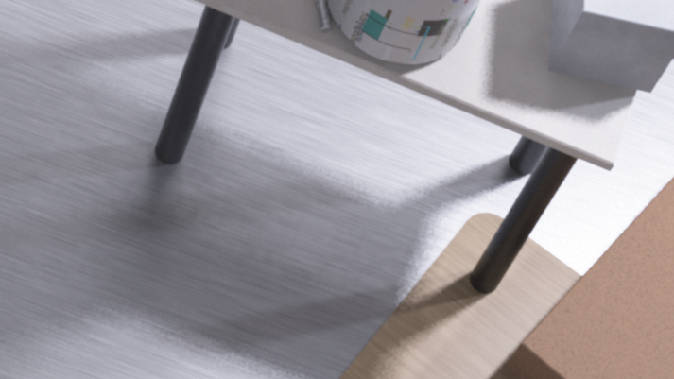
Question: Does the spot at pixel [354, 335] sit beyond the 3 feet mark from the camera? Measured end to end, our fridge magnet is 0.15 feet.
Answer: yes

